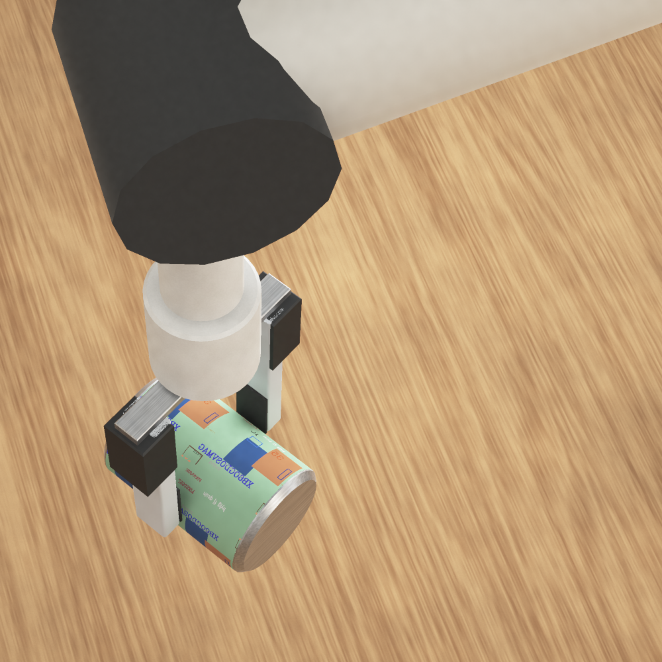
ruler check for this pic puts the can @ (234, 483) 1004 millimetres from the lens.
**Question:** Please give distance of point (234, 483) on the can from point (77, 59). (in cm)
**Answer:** I get 35.9 centimeters.

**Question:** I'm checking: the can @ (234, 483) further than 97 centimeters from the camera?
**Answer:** Yes.

